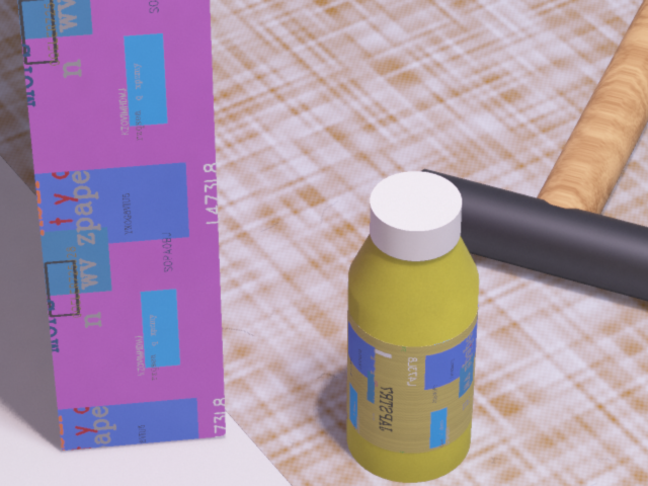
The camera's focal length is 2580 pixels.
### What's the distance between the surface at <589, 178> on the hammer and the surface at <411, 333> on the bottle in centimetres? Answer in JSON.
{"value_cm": 16.2}

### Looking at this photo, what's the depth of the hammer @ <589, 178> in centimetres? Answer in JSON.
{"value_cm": 98.5}

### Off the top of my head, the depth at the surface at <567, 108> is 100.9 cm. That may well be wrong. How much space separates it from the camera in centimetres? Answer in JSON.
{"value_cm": 105.5}

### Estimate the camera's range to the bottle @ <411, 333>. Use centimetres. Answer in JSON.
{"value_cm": 85.1}

